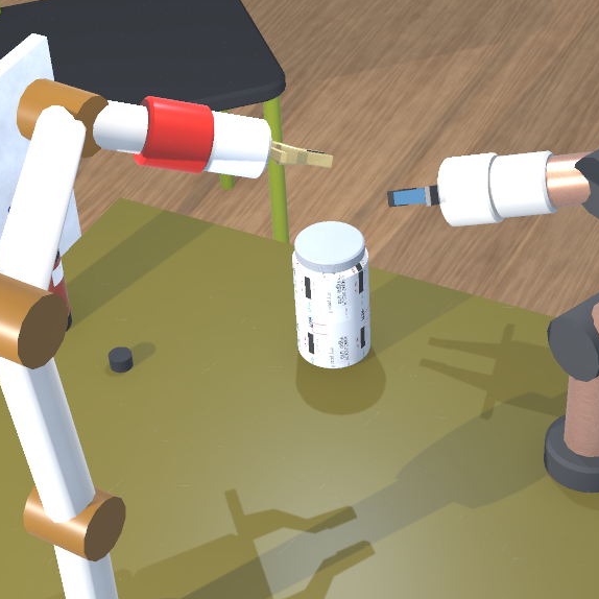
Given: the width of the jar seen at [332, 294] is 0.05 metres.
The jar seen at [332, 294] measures 0.05 metres across.
